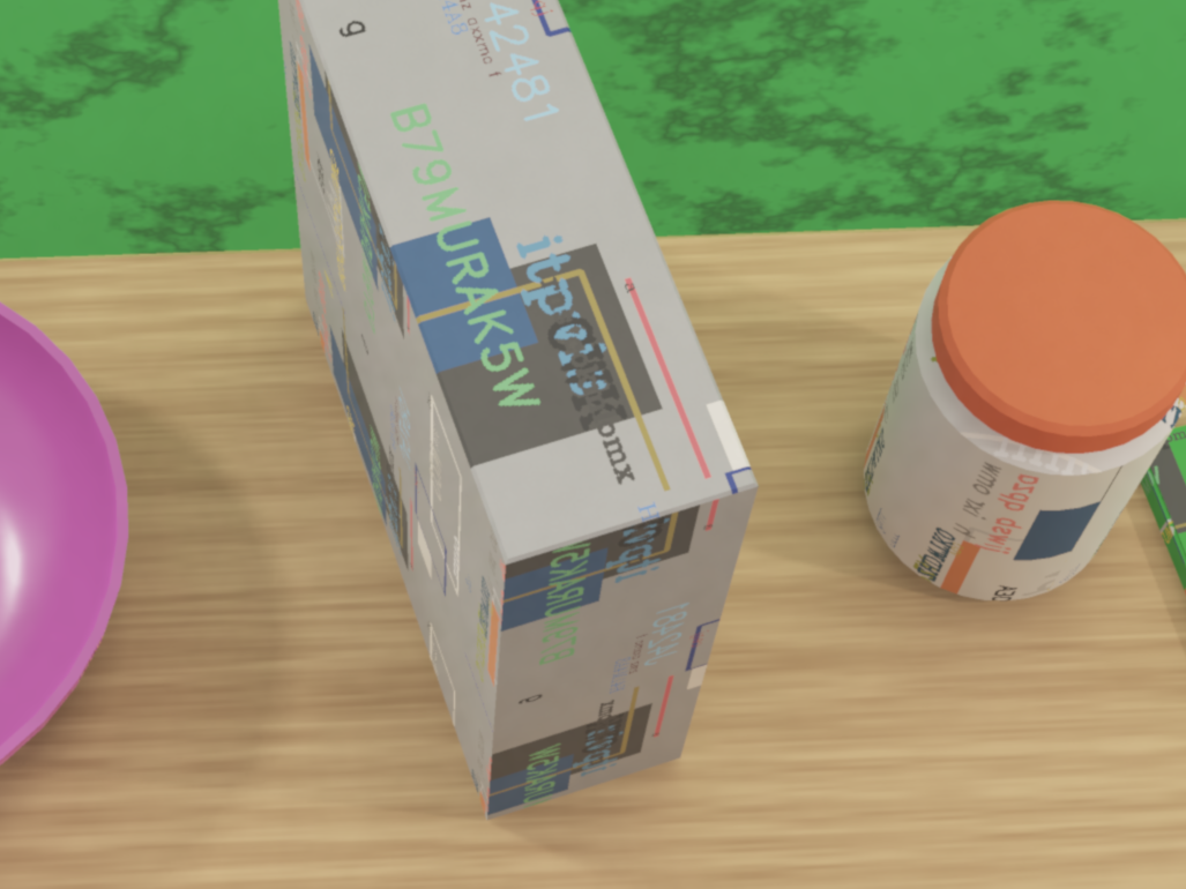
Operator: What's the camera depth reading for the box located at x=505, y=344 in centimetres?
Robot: 59.2
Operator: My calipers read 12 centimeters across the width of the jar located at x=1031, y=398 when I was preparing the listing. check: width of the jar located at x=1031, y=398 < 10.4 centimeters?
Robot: no
